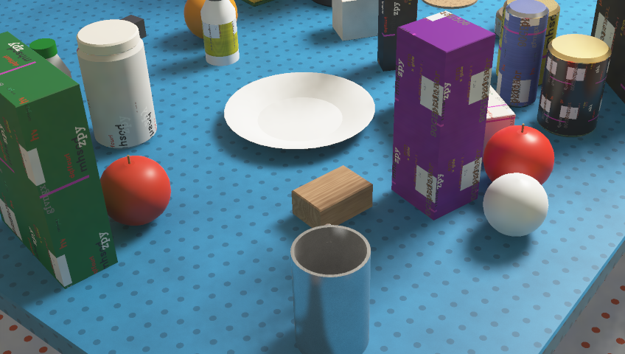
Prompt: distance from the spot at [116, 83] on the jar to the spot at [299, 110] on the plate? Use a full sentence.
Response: Between the spot at [116, 83] on the jar and the spot at [299, 110] on the plate, the distance is 0.246m.

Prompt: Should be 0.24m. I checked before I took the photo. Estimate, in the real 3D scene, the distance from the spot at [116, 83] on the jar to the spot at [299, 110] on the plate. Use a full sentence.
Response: In the real scene, the spot at [116, 83] on the jar and the spot at [299, 110] on the plate are separated by 0.24m, point to point.

